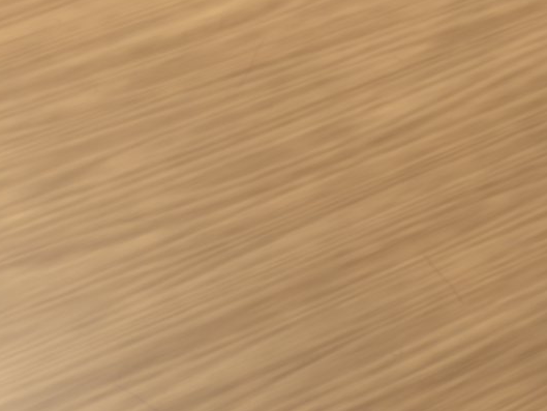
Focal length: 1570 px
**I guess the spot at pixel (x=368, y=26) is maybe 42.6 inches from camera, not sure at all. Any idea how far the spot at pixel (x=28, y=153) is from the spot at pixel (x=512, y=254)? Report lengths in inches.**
7.7 inches

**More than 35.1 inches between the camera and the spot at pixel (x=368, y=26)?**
no

